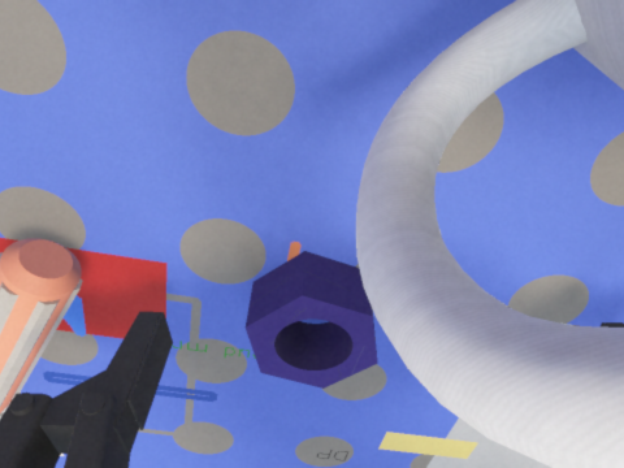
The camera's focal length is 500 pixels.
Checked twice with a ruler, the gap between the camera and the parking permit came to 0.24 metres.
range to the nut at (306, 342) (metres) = 0.14
